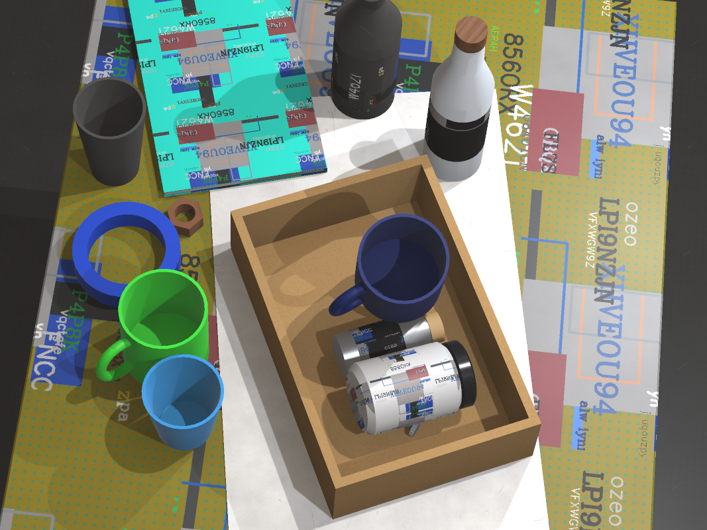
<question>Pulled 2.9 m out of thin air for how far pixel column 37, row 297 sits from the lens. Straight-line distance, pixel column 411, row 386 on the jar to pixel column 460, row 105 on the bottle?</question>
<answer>0.28 m</answer>
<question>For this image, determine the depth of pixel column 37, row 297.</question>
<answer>3 m</answer>
